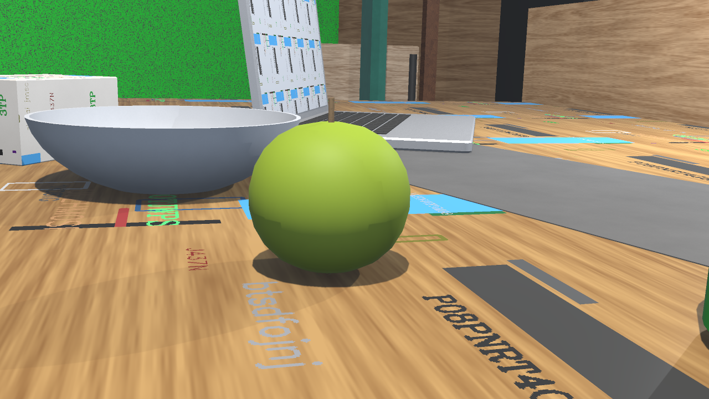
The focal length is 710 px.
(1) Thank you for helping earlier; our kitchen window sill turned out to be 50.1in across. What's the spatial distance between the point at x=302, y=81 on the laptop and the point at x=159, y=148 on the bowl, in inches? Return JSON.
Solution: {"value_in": 19.8}
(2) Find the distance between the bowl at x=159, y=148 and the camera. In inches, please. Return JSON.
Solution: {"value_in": 16.1}
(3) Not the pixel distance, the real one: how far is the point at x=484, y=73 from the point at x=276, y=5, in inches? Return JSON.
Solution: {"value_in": 96.8}
